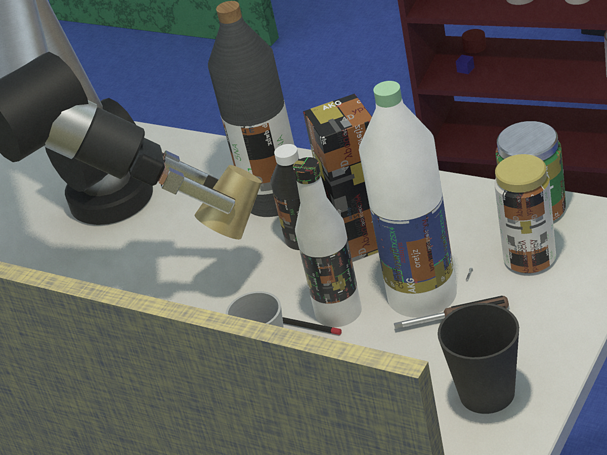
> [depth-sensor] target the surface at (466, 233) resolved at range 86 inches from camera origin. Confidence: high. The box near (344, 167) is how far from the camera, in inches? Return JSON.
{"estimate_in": 81.6}
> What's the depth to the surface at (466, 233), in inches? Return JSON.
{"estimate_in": 86}
